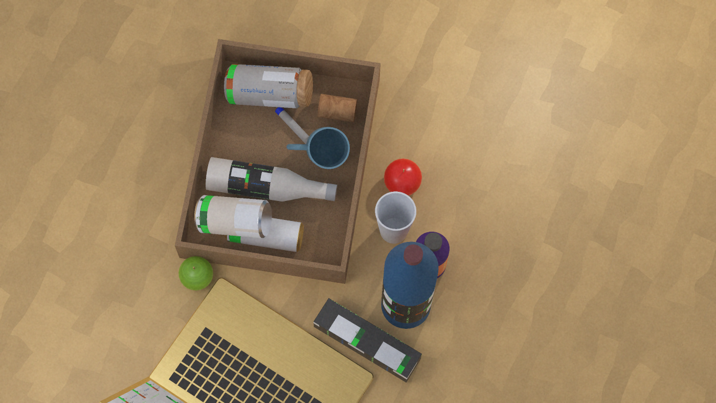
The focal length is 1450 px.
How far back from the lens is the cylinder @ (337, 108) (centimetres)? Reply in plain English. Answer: Measured from the camera, the cylinder @ (337, 108) is 265 cm away.
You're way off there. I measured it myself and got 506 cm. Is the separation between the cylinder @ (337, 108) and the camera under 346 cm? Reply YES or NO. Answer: NO
